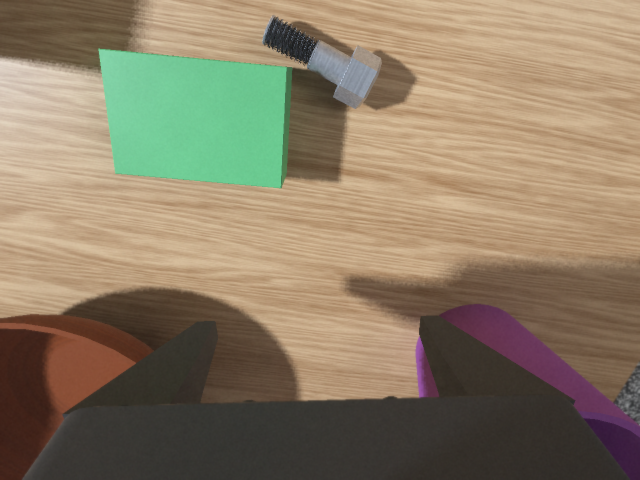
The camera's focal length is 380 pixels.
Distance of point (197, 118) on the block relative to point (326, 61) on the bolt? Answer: 55 mm
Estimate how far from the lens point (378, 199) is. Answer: 186 mm
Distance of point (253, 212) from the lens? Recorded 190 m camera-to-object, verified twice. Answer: I think there's been a mix-up: it looks like 190 mm, not 190 m.
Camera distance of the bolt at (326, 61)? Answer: 148 mm
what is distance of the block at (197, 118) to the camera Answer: 148 mm
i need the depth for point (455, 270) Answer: 202 mm
